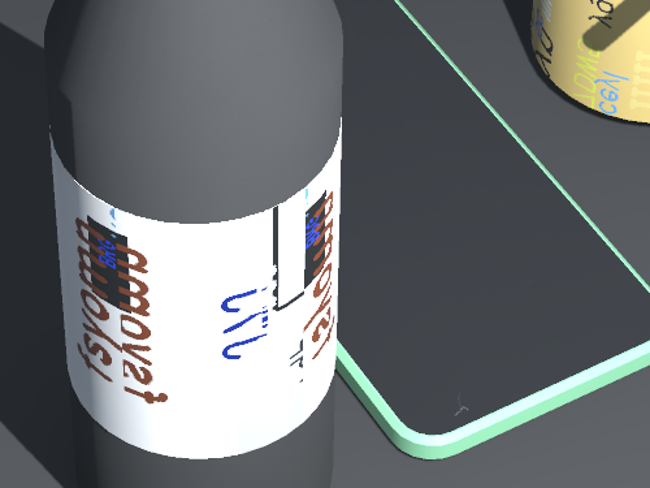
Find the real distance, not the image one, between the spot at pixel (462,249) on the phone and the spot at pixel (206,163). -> Taking depth into account, the spot at pixel (462,249) on the phone and the spot at pixel (206,163) are 0.164 m apart.
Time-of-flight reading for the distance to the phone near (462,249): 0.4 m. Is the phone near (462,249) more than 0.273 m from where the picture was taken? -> yes
